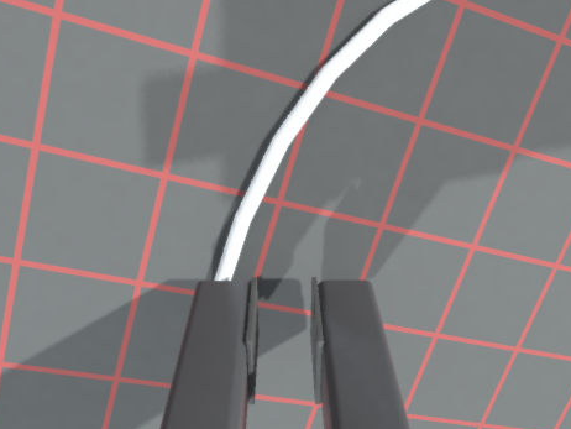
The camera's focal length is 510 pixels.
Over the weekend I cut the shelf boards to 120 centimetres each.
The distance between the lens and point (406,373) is 15.8 centimetres.
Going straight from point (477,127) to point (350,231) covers 4.3 centimetres.
